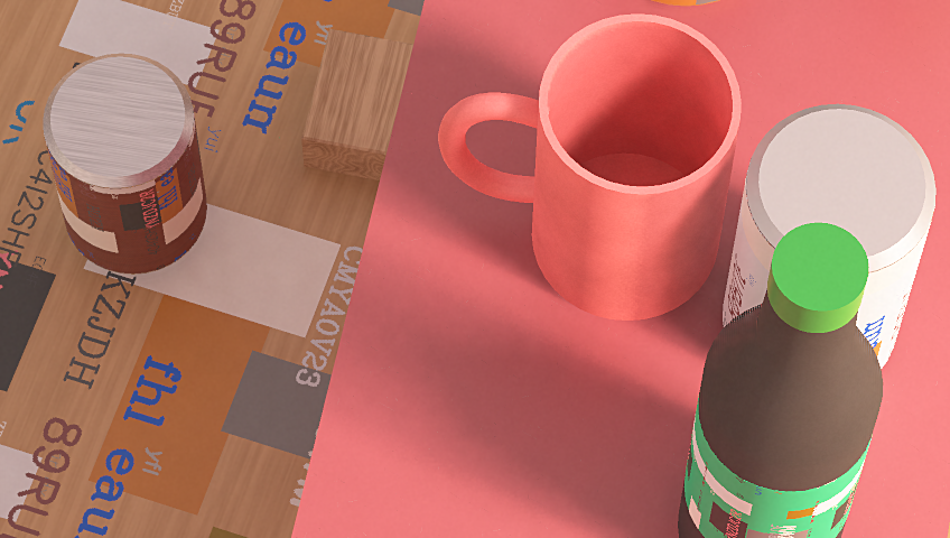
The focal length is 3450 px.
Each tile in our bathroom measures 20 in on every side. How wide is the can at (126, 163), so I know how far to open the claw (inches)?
2.9 in.
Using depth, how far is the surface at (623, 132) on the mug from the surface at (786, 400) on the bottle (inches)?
9 in.
